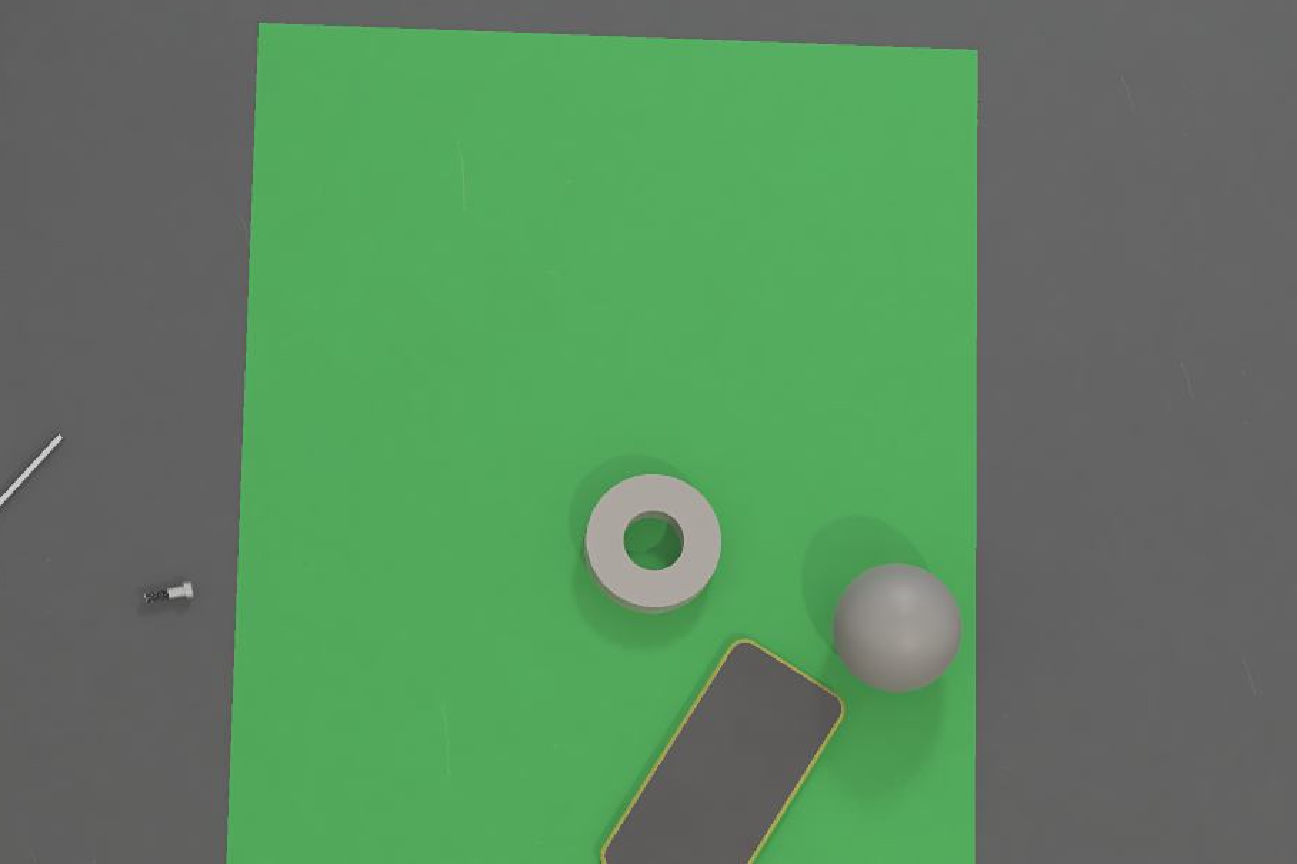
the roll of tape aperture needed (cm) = 7
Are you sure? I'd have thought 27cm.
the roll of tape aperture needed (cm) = 7
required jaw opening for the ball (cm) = 6
